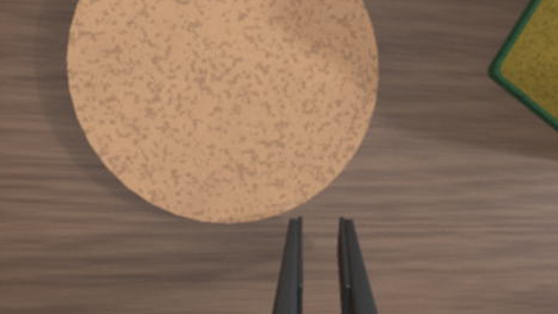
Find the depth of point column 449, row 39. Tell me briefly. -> Point column 449, row 39 sits about 173 mm away.
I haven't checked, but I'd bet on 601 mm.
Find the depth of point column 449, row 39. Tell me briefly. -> Looks like 173 mm.
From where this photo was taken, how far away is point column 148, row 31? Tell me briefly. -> It's about 150 mm away.
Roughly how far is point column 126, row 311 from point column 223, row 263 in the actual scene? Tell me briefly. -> Close to 29 mm.
